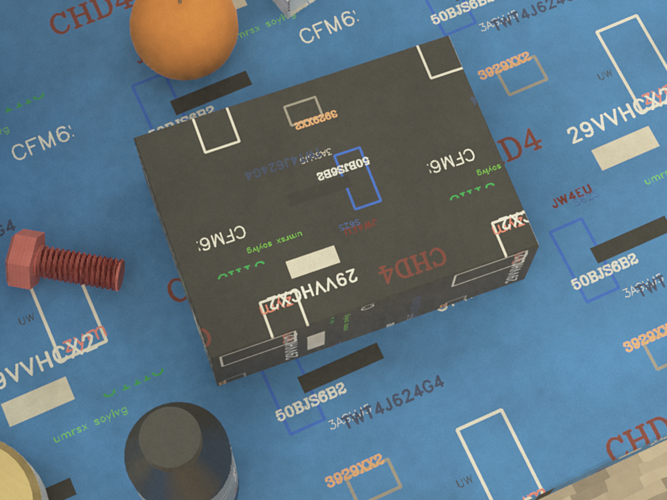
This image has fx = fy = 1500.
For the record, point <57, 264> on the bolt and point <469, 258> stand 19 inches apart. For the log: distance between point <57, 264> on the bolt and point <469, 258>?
19 inches
